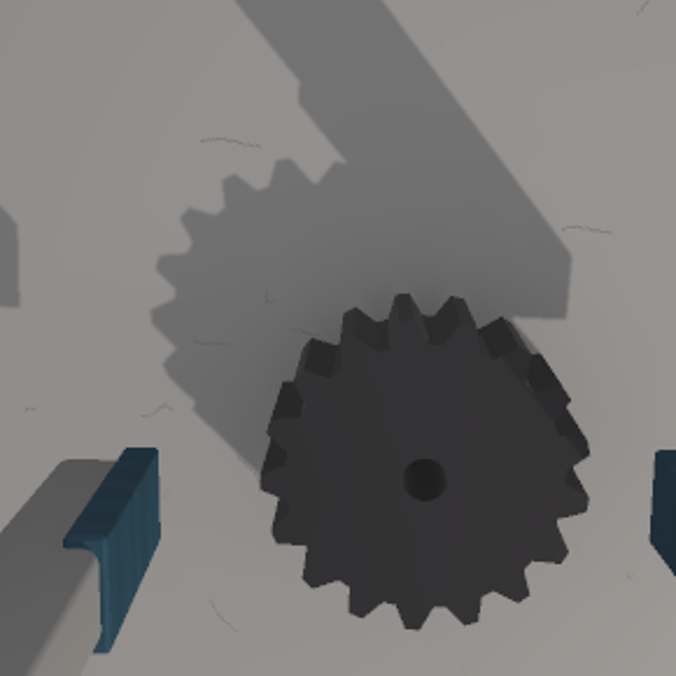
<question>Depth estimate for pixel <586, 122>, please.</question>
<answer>14.3 cm.</answer>
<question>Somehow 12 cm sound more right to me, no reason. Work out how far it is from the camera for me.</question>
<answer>14.3 cm.</answer>
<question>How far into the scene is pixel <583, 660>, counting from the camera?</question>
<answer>17 cm.</answer>
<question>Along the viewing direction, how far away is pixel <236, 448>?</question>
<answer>16.1 cm.</answer>
